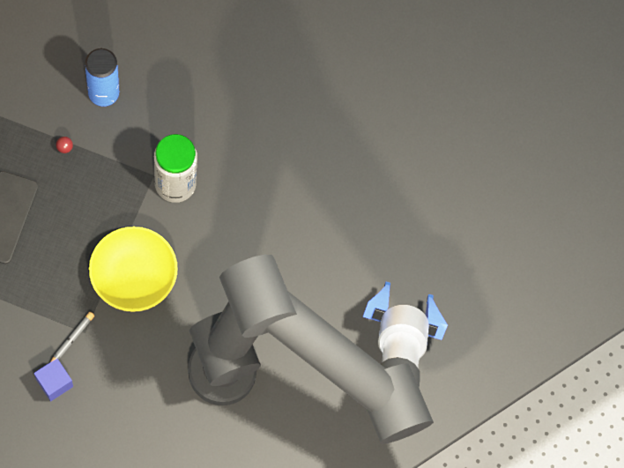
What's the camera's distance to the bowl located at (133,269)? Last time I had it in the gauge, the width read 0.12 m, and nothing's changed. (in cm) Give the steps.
Physical size = 12.0 cm (given)
Opposite edges: (90, 269), (176, 269)
Size in pixels = 176 - 90 = 86 px
Focal length ≈ 1830 px
Distance = focal length · physical size / size in pixels = 1830 · 12.0 / 86 = 255.3 cm
